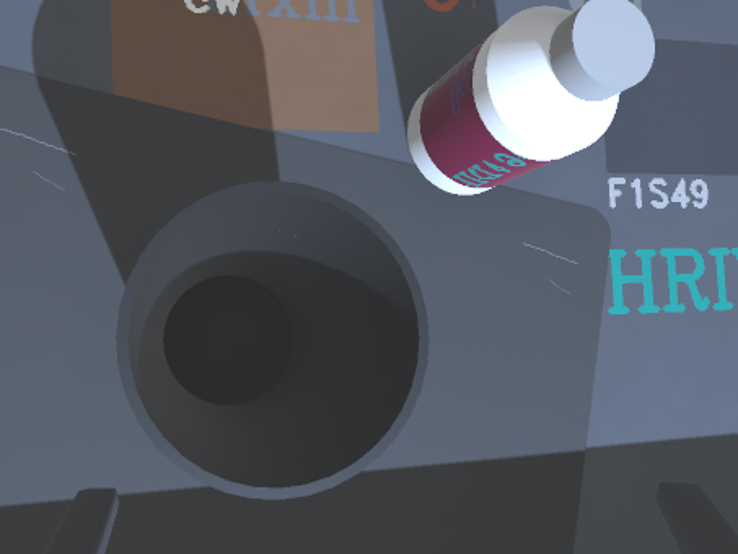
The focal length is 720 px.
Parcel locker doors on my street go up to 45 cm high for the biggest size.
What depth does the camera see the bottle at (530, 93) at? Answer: 25 cm
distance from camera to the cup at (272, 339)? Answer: 29.9 cm
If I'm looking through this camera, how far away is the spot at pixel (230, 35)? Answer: 31 cm
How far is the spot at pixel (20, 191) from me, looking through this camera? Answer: 27.6 cm
